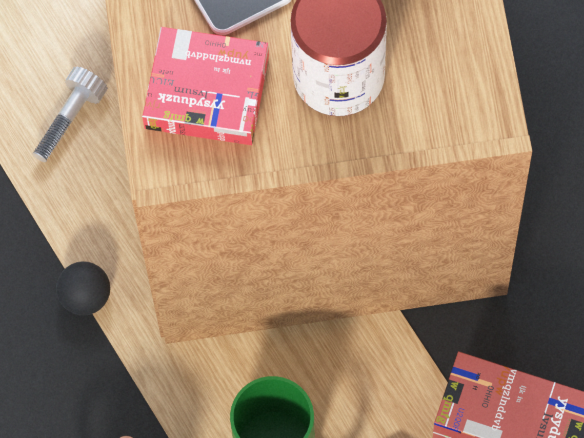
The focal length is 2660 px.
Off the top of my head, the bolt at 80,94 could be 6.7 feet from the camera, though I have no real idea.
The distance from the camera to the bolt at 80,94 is 8.2 feet.
